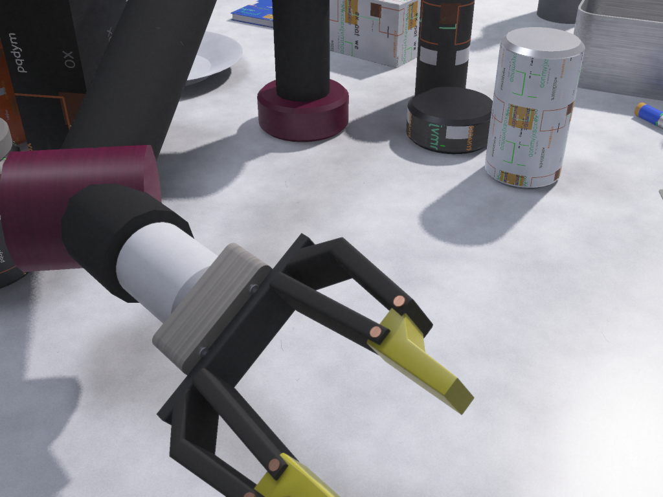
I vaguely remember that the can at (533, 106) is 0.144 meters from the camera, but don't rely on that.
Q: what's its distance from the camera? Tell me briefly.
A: The depth is 0.599 meters.
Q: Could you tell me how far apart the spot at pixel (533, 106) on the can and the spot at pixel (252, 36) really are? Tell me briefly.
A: I get 0.487 meters.
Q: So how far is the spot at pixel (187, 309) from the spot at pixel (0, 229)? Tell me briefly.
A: roughly 0.242 meters
